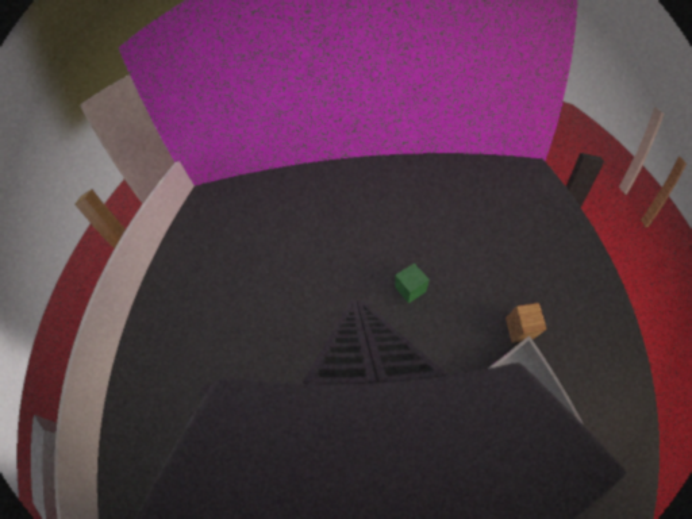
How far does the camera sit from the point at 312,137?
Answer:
60.9 cm
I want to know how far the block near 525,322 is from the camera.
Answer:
28.7 cm
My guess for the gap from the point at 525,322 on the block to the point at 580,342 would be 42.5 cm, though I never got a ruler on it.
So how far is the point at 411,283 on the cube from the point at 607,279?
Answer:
45.6 cm
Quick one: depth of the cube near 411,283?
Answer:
36.3 cm
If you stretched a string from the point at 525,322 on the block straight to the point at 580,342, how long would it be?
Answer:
15.2 cm
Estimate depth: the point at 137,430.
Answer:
28.1 cm
